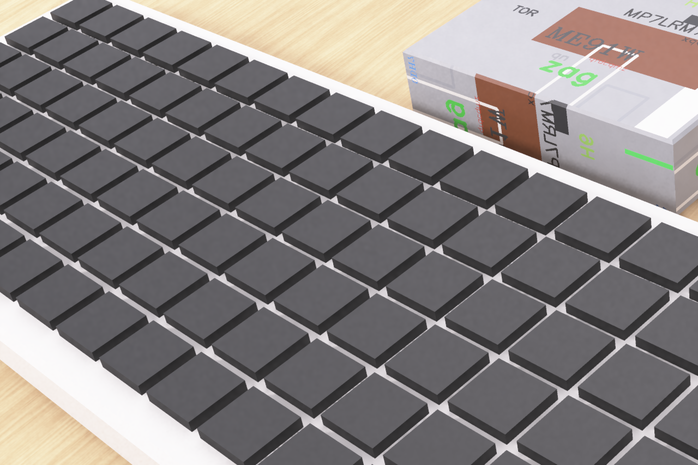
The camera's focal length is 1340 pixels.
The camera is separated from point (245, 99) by 39.6 cm.
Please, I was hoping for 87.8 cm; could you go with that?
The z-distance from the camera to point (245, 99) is 39.6 cm.
